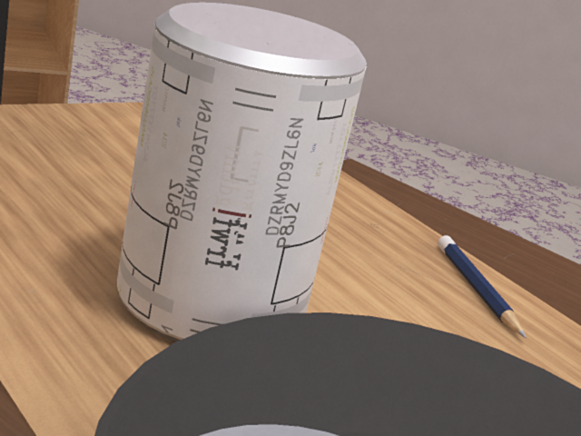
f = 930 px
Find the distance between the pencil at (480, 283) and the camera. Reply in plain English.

The distance from the camera to the pencil at (480, 283) is 416mm.

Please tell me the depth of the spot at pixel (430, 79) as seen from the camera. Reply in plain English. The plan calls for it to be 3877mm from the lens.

The distance between the lens and the spot at pixel (430, 79) is 3684mm.

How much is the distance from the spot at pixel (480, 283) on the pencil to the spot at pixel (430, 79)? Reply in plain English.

A string stretched from the spot at pixel (480, 283) on the pencil to the spot at pixel (430, 79) would measure 3353mm.

